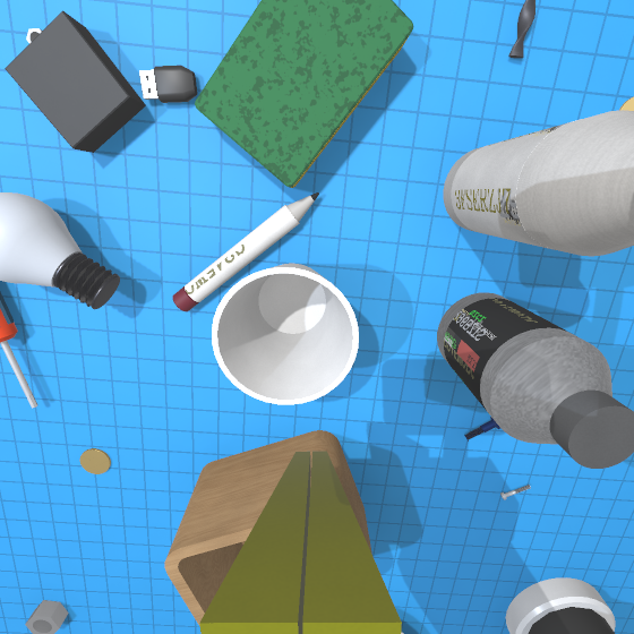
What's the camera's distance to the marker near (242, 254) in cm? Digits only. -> 23.9
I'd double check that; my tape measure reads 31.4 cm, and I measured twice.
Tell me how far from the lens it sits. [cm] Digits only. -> 31.4
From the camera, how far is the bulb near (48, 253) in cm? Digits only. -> 27.9
